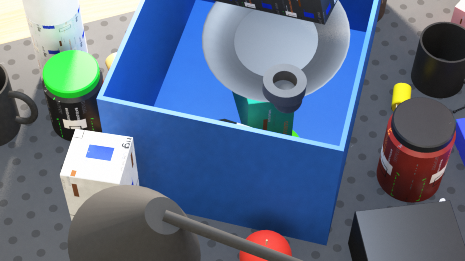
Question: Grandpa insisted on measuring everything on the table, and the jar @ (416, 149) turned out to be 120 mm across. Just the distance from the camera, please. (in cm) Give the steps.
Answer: Actual span = 12.0 cm, as given
Opposite edges: (384, 139), (447, 160)
Span in pixels = sqrt((447 - 384)^2 + (160 - 139)^2) = 66 px
Focal length: about 920 px
Depth = focal length * actual span / span in pixels = 920 * 12.0 / 66 = 167.3 cm
